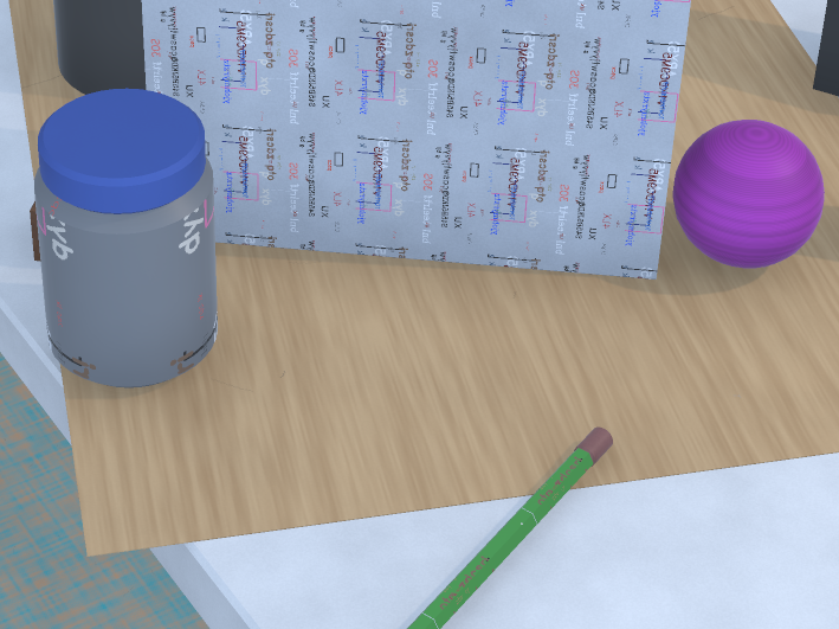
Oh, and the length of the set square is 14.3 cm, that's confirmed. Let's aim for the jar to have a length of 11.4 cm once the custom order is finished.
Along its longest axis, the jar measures 10.5 cm.
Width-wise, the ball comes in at 5.5 cm.
